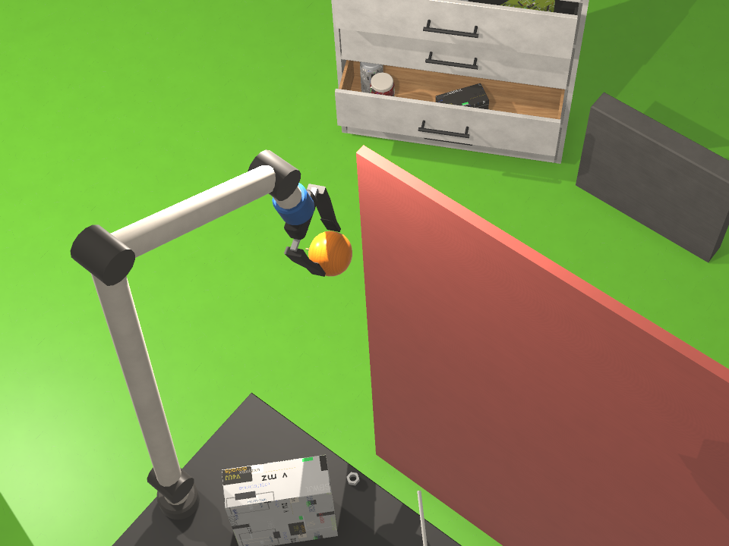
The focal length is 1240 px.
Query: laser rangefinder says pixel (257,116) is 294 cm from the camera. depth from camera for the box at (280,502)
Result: 150 cm
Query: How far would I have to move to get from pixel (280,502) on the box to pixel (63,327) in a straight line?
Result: 129 cm
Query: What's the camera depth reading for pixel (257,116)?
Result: 294 cm
